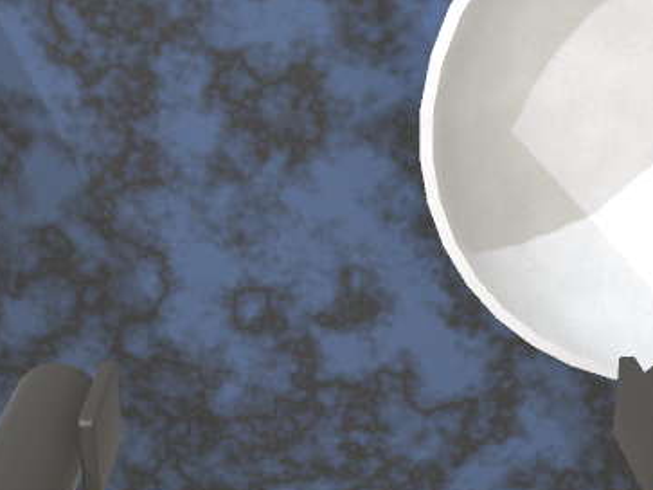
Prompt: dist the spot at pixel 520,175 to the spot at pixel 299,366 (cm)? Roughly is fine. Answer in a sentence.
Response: The straight-line distance between the spot at pixel 520,175 and the spot at pixel 299,366 is 9 centimetres.

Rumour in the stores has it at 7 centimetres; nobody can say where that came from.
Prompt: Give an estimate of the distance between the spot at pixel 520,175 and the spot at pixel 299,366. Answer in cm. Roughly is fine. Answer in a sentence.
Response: Measured in 3D, the distance from the spot at pixel 520,175 to the spot at pixel 299,366 is 9 centimetres.

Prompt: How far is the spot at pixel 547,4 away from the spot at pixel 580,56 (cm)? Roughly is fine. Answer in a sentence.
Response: The spot at pixel 547,4 and the spot at pixel 580,56 are 2 centimetres apart.

